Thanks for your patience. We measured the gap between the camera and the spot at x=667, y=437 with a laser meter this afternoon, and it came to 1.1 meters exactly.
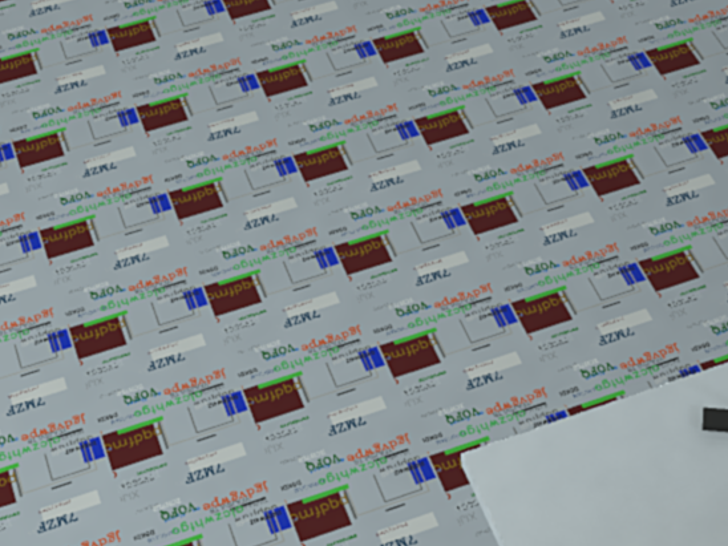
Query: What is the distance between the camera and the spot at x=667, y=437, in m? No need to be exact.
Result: 1.1 meters
